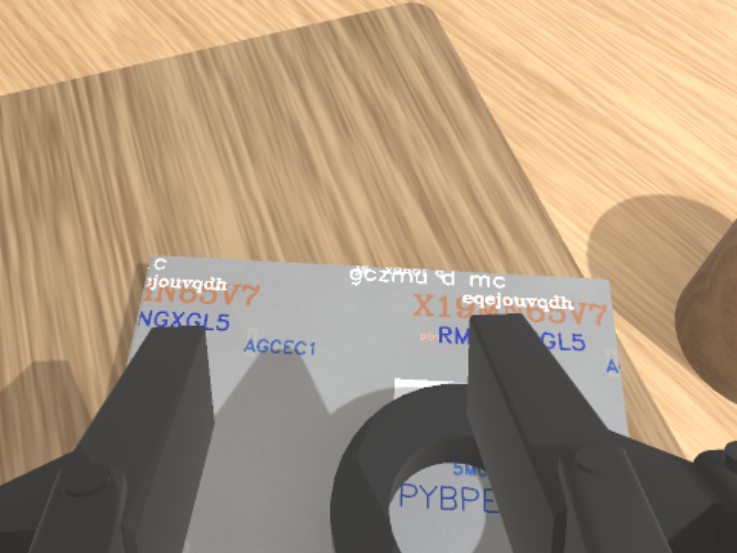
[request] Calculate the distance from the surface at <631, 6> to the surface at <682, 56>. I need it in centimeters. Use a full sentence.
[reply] The surface at <631, 6> and the surface at <682, 56> are 2.8 cm apart.
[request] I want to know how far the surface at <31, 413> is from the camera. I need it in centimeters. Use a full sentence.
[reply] The distance between the lens and the surface at <31, 413> is 20.2 cm.
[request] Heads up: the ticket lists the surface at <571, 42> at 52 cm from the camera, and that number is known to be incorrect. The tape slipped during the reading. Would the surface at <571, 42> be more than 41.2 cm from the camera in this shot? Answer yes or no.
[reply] no
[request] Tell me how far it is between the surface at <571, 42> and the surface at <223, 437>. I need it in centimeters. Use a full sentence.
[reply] Going straight from the surface at <571, 42> to the surface at <223, 437> covers 18.5 cm.
